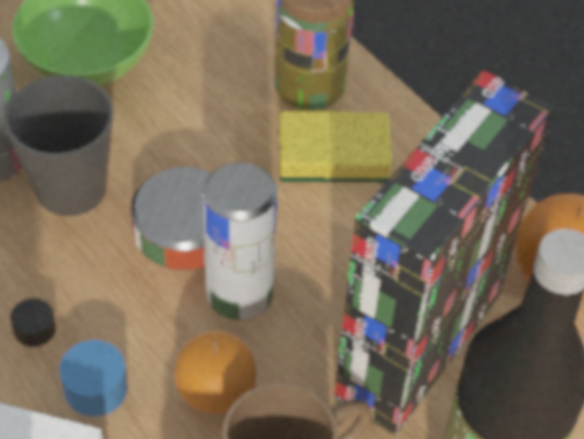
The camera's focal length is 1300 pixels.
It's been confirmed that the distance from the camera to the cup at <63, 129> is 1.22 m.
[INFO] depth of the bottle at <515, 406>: 0.85 m
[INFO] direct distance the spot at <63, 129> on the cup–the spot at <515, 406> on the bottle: 0.56 m
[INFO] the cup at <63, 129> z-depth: 1.22 m
